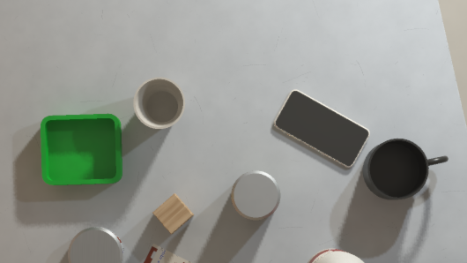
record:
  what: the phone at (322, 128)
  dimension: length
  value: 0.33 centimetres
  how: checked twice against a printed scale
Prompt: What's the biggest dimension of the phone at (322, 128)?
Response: About 14 centimetres, going by the photo. Is 0.33 centimetres a typo?

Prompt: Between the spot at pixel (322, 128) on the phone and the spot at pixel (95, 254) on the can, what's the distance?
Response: 40 centimetres

